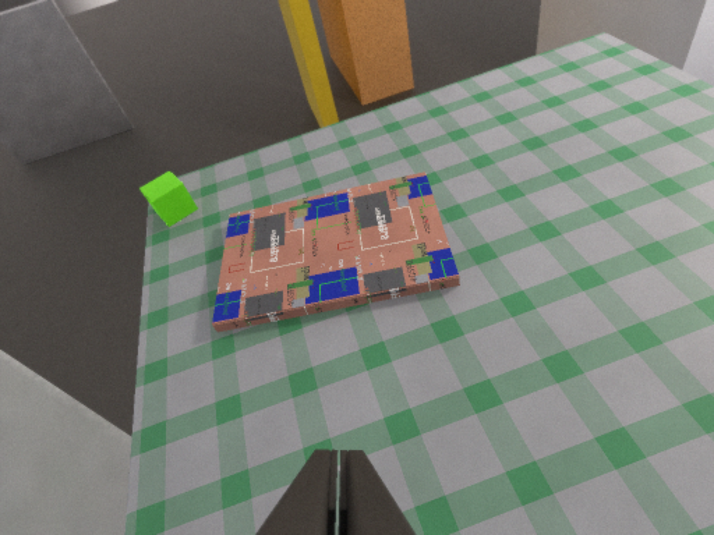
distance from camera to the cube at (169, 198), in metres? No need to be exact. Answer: It's roughly 0.46 m from the lens.
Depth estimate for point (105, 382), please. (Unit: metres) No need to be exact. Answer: About 1.17 m from the camera.
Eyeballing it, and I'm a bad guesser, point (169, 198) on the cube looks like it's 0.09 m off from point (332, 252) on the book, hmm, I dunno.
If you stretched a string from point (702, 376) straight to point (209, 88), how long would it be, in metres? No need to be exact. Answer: The distance is about 2.42 m.
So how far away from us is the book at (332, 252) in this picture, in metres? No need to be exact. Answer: The depth is 0.39 m.
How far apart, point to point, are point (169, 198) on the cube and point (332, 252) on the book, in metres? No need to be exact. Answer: Roughly 0.2 m.
